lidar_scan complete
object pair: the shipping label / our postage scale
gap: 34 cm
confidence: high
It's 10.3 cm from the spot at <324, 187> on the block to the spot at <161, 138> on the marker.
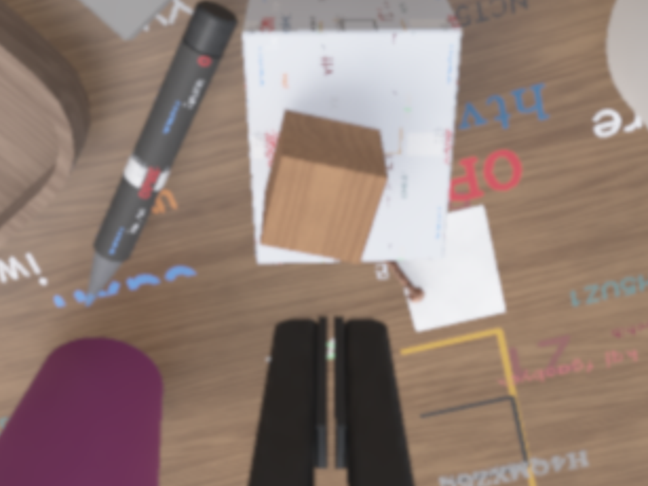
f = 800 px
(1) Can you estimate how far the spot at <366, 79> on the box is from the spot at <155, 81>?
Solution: ~10.5 cm.
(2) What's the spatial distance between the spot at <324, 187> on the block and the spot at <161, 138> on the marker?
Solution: 10.3 cm.
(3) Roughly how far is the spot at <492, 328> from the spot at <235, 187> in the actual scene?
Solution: ~13.9 cm.
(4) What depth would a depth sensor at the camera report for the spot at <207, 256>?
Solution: ~35.2 cm.
